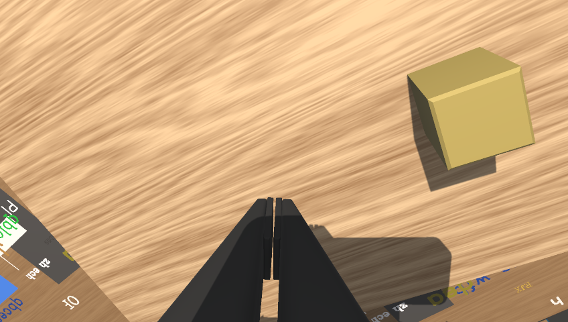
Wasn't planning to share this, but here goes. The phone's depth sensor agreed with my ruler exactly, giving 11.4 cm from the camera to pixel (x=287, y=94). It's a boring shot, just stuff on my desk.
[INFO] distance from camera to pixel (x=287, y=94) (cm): 11.4
